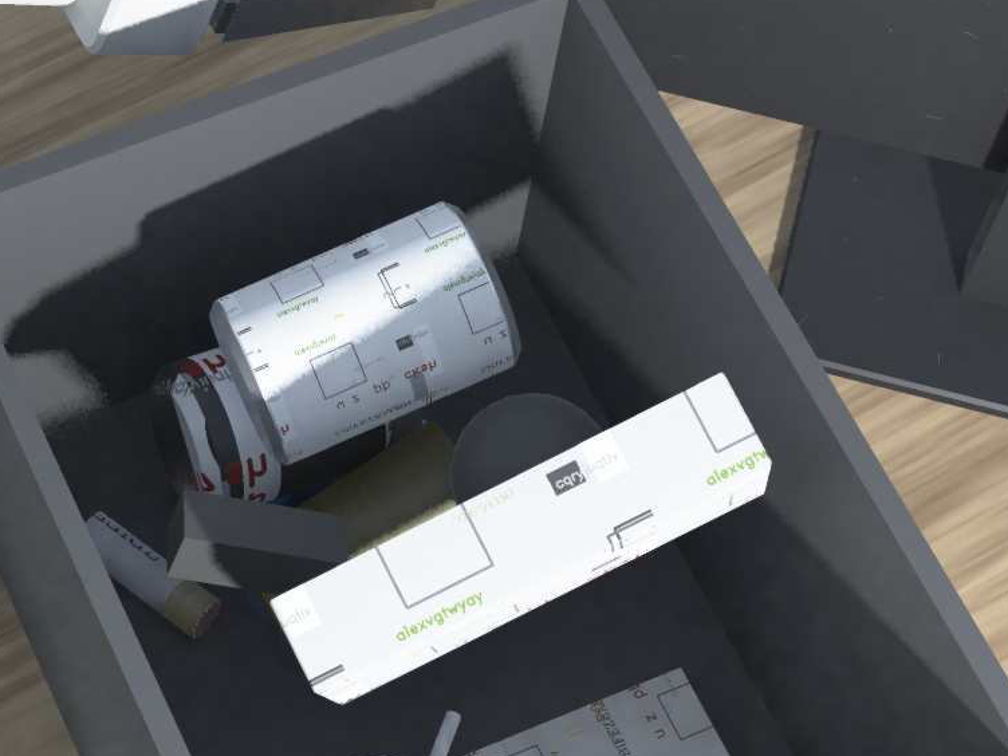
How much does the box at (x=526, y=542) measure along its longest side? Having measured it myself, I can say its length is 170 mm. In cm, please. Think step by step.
Physical size = 17.0 cm (as stated)
No estimate is needed, so the answer is 17.0 cm.
